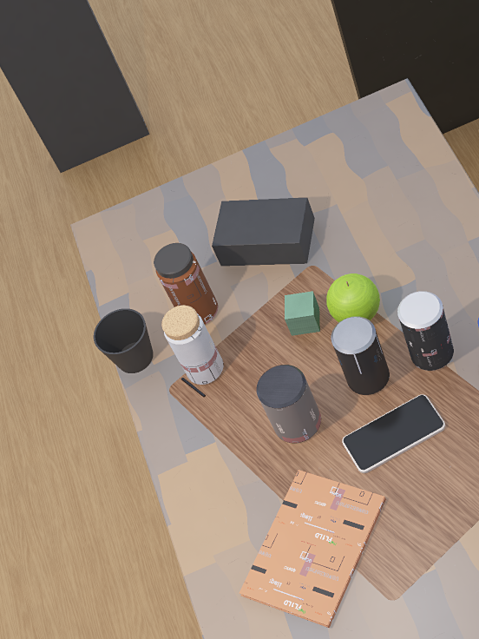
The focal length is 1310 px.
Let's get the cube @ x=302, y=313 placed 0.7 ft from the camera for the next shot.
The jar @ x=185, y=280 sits 6.7 ft from the camera.
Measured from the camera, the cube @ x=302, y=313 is 6.7 ft away.
